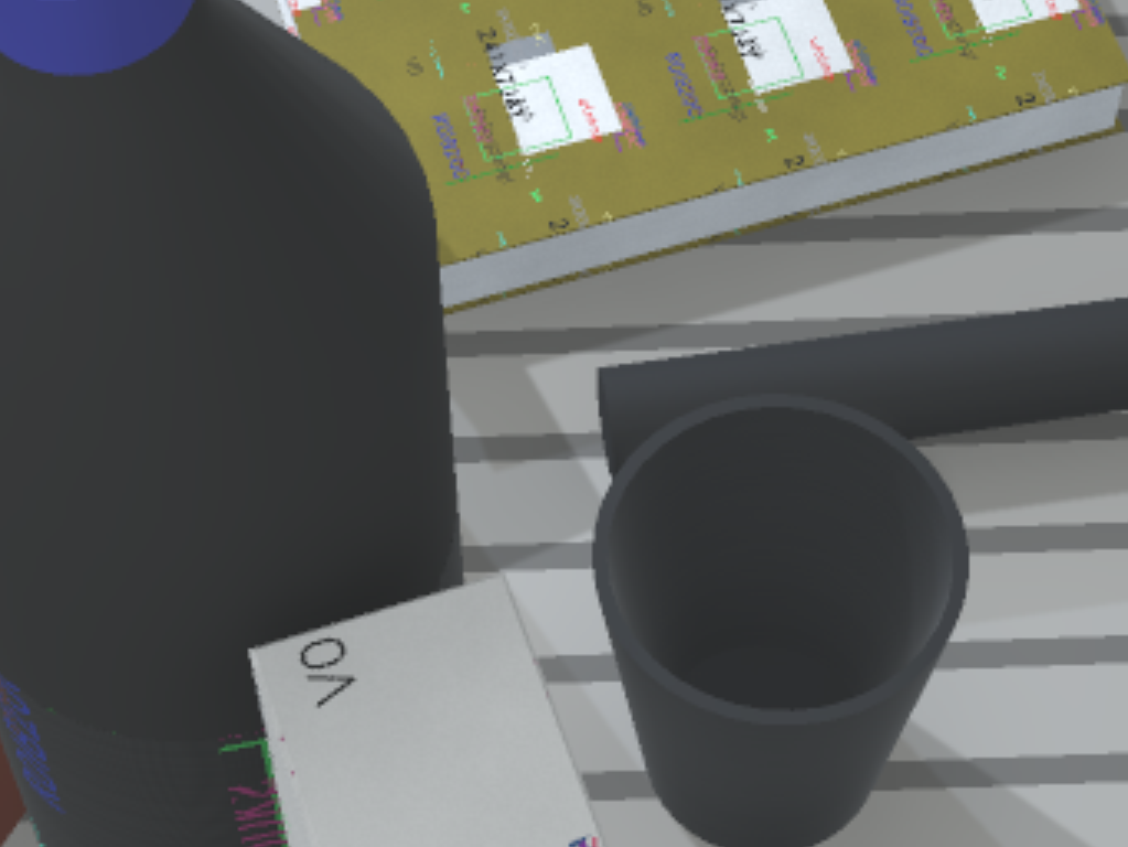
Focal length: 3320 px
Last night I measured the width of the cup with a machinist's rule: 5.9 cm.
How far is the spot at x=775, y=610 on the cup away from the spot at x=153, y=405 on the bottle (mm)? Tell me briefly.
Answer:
227 millimeters
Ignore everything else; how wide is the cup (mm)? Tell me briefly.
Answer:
59 millimeters
